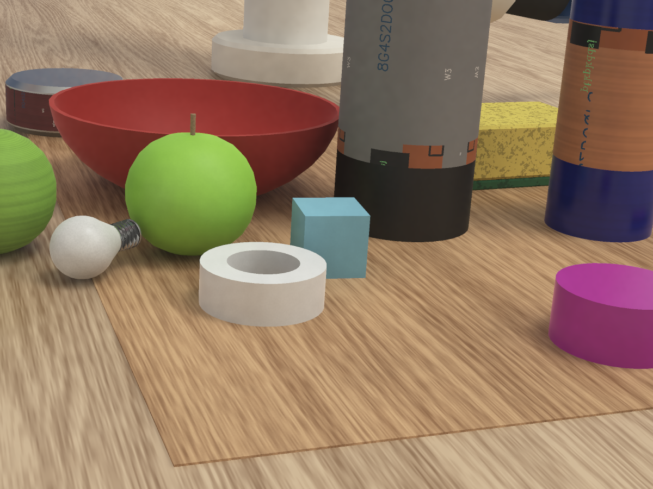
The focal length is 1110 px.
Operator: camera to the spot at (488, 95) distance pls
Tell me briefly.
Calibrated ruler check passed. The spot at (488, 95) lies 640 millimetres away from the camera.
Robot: 640 millimetres.
